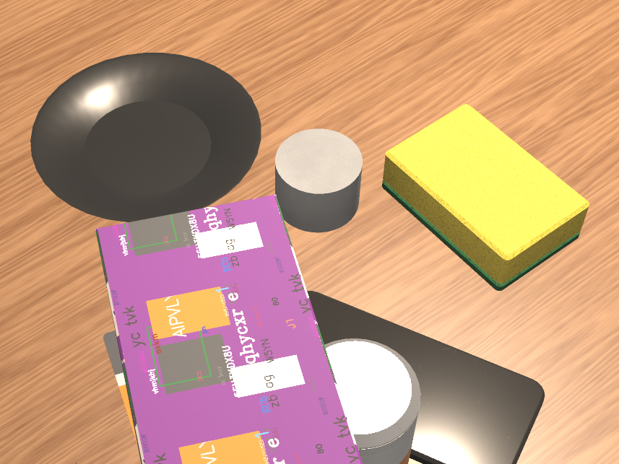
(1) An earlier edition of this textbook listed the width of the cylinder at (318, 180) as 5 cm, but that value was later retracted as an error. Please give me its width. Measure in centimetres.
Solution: 4.9
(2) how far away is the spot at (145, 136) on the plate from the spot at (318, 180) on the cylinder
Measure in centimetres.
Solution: 12.9
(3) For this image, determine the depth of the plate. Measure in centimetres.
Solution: 75.3
